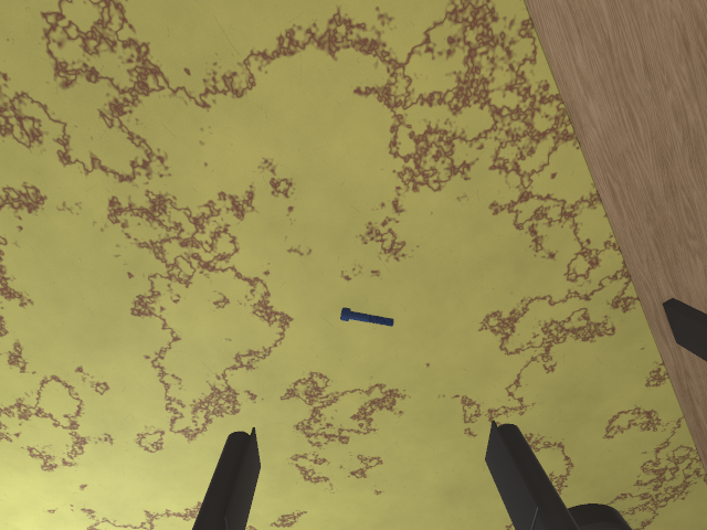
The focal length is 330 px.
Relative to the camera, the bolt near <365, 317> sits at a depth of 0.232 m.
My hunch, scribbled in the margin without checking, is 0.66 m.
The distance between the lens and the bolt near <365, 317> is 0.232 m.
